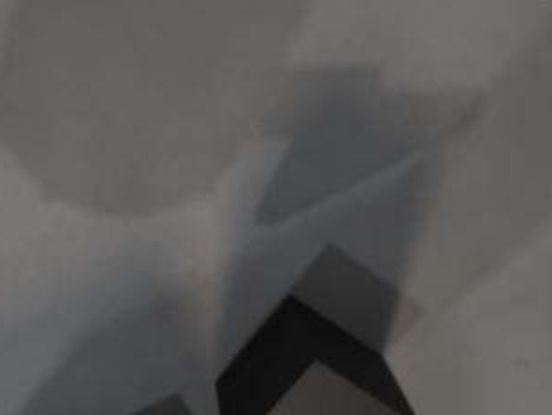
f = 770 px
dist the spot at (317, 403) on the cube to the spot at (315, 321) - 3 cm
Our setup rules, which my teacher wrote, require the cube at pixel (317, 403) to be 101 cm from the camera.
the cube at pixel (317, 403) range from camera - 19 cm
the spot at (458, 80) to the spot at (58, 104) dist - 10 cm
